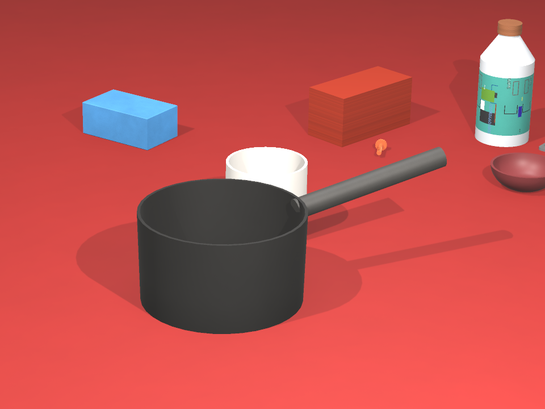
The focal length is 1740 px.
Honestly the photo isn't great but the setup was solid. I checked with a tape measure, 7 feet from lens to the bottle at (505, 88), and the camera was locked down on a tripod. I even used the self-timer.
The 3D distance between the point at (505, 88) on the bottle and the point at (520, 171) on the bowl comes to 0.4 feet.
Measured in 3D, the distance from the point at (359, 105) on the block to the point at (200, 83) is 1 foot.
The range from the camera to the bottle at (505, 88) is 7 feet.
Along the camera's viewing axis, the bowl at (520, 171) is 6.8 feet out.
